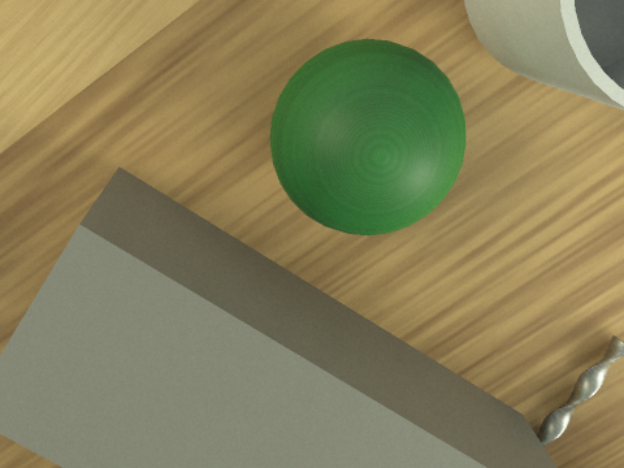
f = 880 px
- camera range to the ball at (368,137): 0.23 m
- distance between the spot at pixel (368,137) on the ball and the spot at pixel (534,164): 0.09 m
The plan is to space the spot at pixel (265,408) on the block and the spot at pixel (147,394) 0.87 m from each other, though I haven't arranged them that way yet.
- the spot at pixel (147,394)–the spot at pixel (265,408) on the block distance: 0.03 m
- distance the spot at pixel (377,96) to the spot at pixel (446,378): 0.11 m
